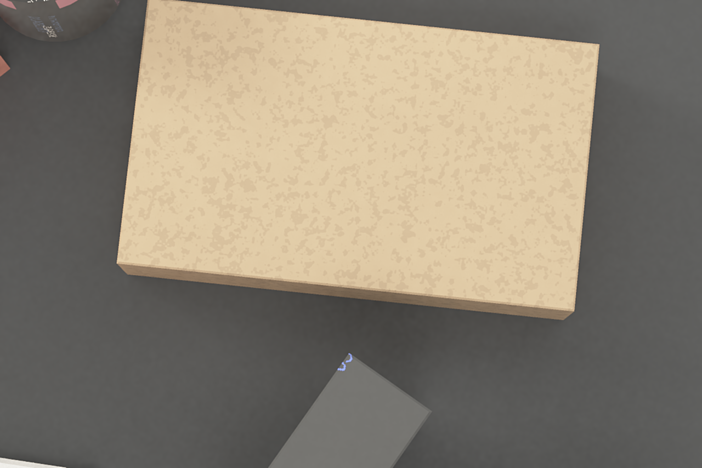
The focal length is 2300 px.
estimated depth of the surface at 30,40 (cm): 100.6
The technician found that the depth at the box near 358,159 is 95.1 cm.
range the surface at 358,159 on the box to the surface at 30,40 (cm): 16.2
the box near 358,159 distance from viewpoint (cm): 95.1
